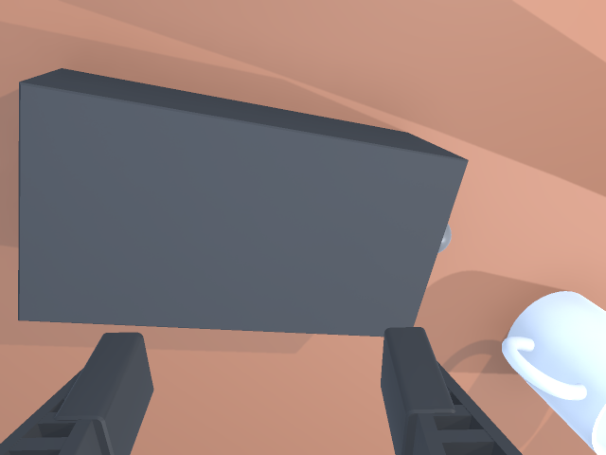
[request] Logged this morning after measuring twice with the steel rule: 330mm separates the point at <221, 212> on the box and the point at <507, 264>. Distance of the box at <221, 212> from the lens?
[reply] ~292mm
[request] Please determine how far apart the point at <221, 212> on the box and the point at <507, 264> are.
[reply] 330mm
